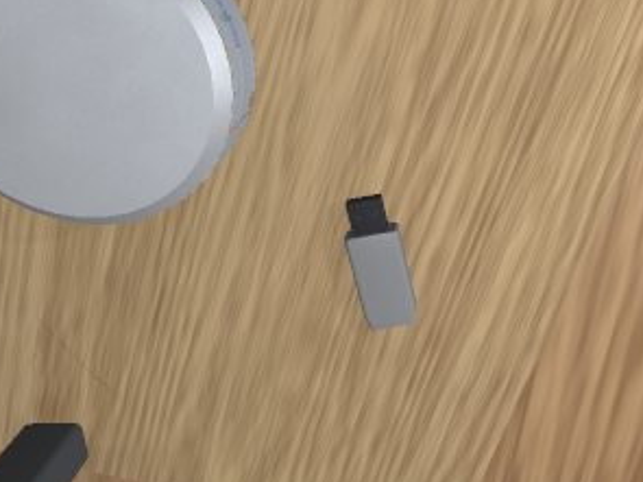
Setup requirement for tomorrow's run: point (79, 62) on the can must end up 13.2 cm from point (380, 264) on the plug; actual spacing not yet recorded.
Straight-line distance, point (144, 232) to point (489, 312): 12.4 cm.
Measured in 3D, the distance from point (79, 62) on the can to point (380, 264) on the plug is 10.8 cm.
